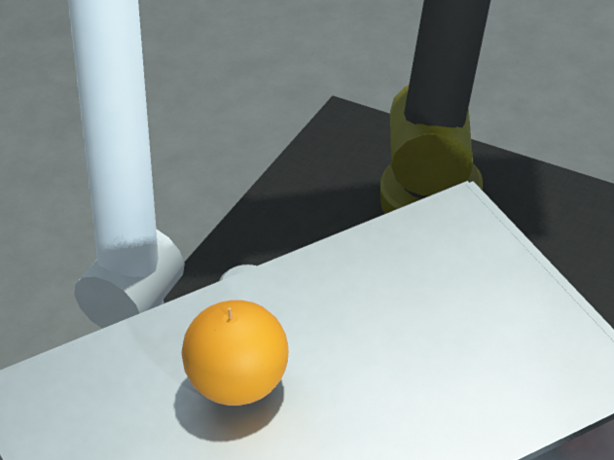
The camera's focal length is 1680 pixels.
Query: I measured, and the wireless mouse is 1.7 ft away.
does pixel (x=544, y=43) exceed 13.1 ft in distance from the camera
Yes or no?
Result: no
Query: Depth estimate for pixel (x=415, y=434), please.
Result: approx. 4.3 ft
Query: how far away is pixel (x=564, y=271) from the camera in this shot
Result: approx. 6 ft
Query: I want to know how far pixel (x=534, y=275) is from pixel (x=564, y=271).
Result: approx. 1.3 ft
